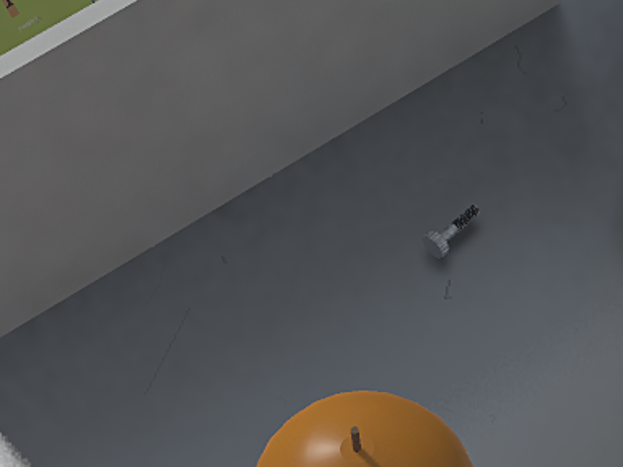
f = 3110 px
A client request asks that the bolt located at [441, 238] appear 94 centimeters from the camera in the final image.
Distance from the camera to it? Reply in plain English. About 105 centimeters.
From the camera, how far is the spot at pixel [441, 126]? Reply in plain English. Looks like 109 centimeters.
